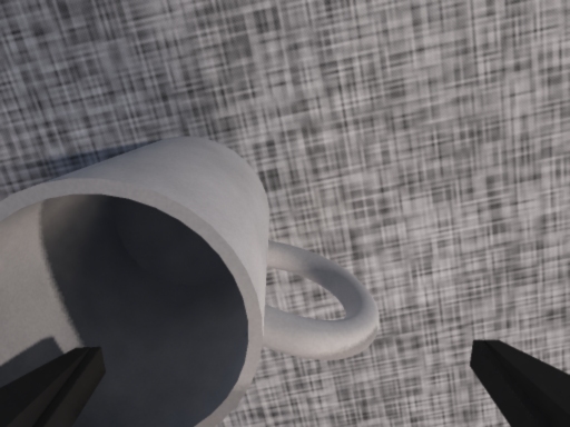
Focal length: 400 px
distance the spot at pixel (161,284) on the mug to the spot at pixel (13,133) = 3.2 inches
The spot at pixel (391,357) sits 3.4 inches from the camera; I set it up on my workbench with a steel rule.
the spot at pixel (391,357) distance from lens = 3.4 inches
